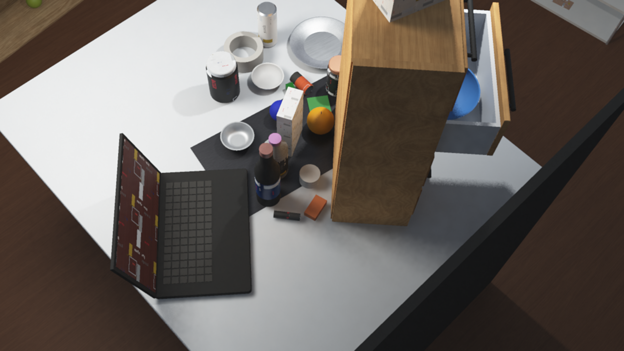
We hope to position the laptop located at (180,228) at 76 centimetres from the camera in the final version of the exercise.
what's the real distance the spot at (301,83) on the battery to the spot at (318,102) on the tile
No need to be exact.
7 centimetres

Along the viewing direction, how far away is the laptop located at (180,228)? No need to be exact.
163 centimetres

